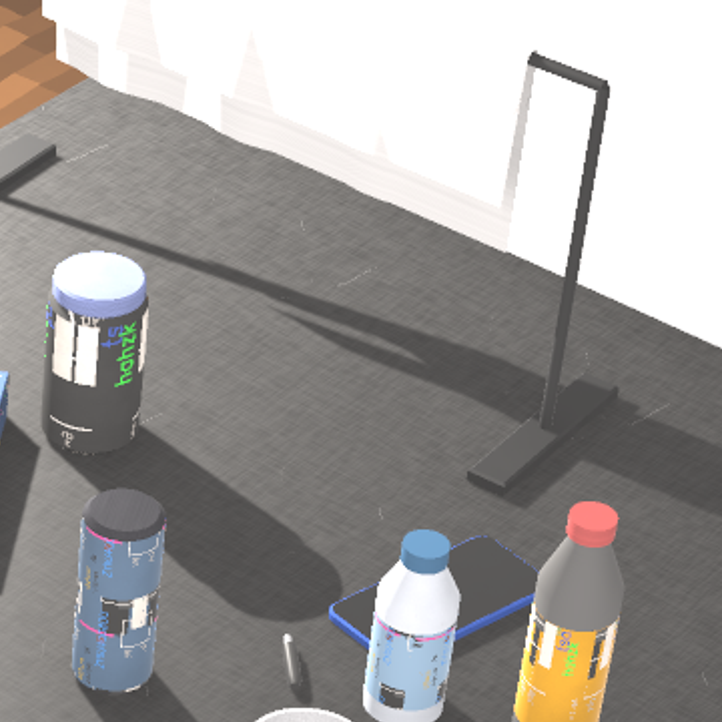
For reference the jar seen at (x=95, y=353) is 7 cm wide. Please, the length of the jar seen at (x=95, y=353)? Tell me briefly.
It's 15 cm long.
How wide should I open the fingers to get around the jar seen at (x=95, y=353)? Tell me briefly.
Using the given value, 7 cm.
